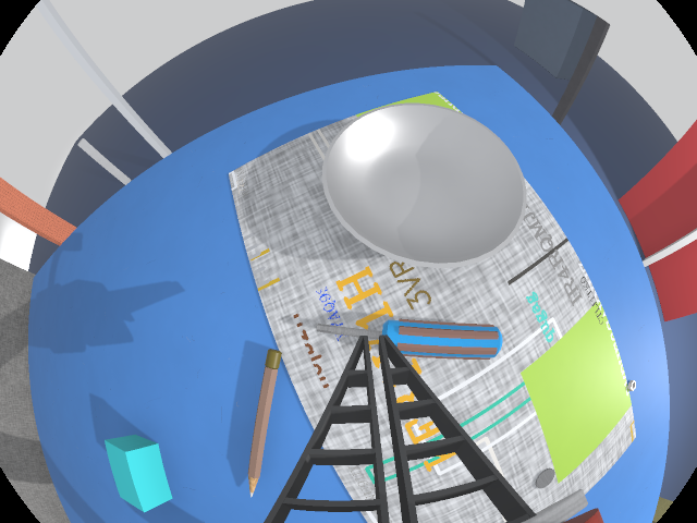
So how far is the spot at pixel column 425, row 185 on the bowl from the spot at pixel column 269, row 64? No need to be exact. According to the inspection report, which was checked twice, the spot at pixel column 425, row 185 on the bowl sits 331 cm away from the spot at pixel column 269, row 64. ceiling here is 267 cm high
331 cm
